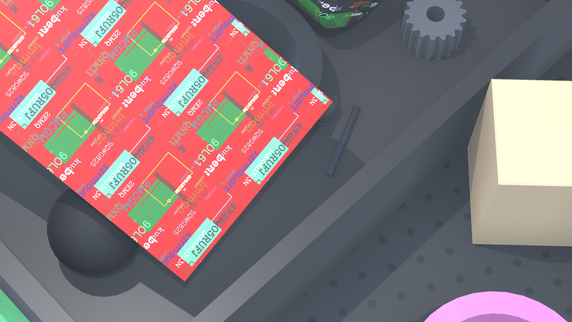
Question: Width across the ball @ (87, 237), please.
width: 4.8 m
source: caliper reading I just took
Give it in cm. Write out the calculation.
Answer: 4.8 m can't be right, so I'll go by the picture.
Distance ≈ 61.1 cm
Edge pixels: (49, 212), (119, 268)
Apparent size = √((119 − 49)² + (268 − 212)²) = 90 px
Focal length ≈ 1130 px
Real size = distance × apparent size / focal length = 61.1 × 90 / 1130 = 4.9 cm
